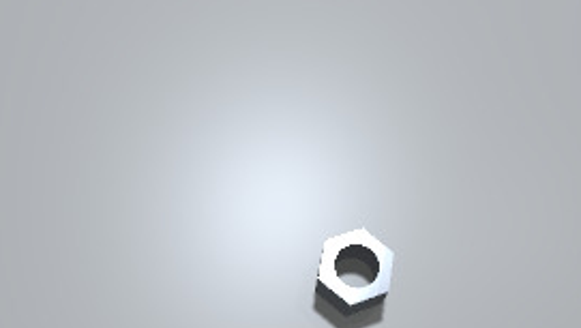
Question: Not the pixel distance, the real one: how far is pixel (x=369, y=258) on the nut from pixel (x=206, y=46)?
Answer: ~5.9 inches.

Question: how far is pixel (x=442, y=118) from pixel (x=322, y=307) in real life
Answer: ~5 inches.

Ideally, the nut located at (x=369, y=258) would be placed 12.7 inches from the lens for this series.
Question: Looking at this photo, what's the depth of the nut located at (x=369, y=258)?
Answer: ~13.7 inches.

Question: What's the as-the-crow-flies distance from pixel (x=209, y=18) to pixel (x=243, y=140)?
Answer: ~3.2 inches.

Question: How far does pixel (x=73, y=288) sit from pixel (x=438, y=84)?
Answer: ~8.4 inches.

